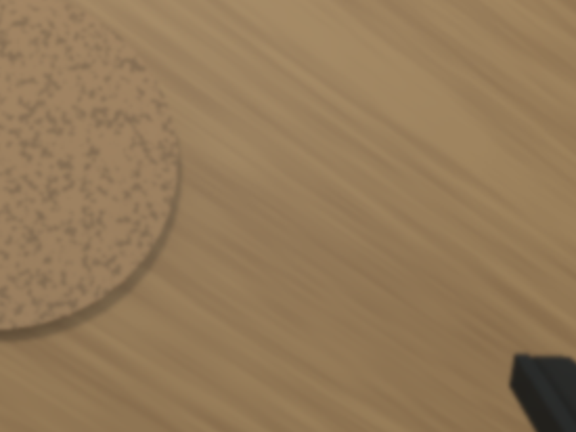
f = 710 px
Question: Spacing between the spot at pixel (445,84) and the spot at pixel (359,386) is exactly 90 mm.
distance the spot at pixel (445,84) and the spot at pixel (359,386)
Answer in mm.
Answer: 90

